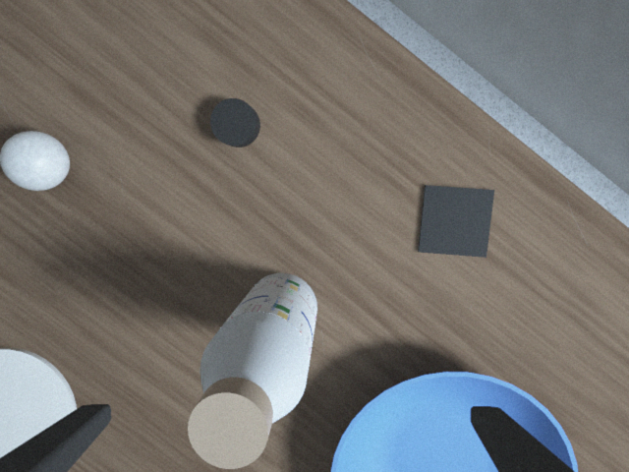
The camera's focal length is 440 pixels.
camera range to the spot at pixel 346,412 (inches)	12.9
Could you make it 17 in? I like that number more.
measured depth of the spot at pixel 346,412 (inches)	12.9
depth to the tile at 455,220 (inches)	11.9
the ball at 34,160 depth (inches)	11
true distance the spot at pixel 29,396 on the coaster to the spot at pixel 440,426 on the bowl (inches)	12.3
